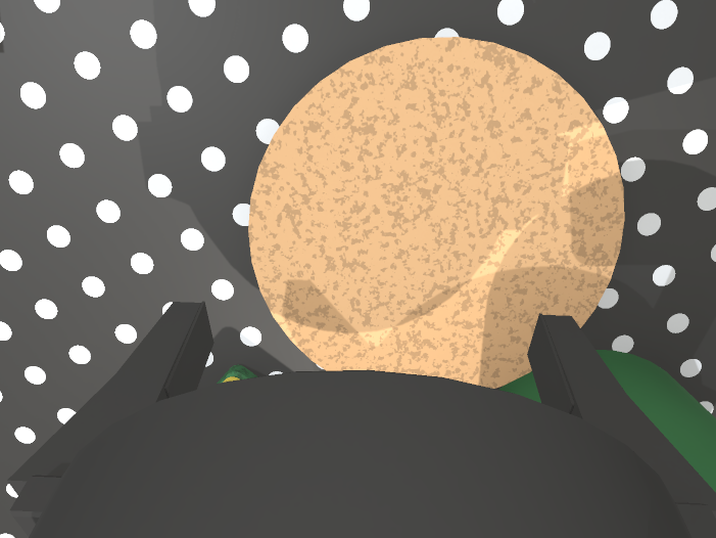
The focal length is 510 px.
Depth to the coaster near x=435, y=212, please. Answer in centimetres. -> Its depth is about 14.1cm.
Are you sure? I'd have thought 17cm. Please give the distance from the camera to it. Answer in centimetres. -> 14.1cm, roughly.
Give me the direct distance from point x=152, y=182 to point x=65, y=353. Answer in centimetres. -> approx 6.3cm
